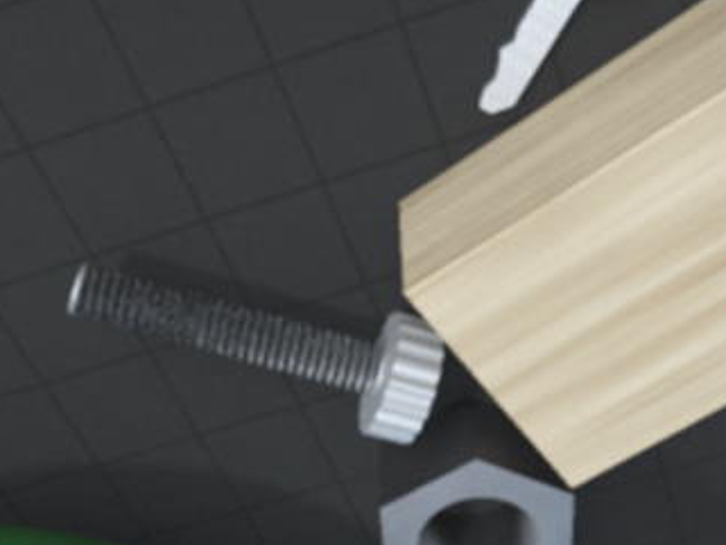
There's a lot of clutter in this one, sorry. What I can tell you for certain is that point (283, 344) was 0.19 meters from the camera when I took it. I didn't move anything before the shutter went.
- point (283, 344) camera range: 0.19 meters
